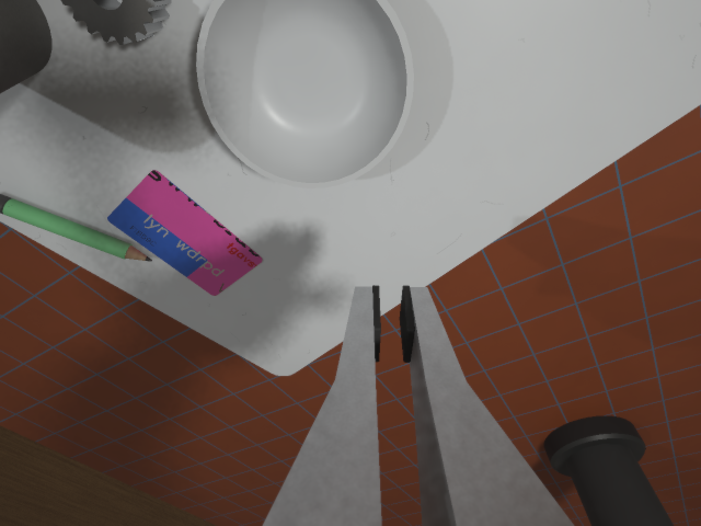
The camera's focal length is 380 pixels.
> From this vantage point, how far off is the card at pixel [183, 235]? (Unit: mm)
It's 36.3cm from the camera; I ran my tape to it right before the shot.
363 mm, as you mentioned.
